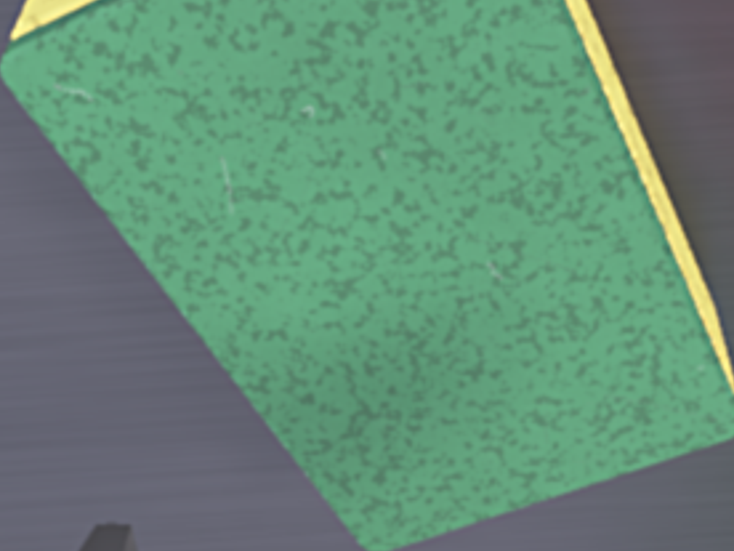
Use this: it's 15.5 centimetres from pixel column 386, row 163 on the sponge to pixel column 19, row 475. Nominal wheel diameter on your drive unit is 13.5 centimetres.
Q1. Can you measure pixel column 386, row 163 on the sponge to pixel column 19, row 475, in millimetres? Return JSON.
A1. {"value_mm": 155}

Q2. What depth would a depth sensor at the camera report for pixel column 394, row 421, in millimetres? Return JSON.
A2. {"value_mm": 271}

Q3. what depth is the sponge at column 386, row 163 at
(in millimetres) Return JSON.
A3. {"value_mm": 234}

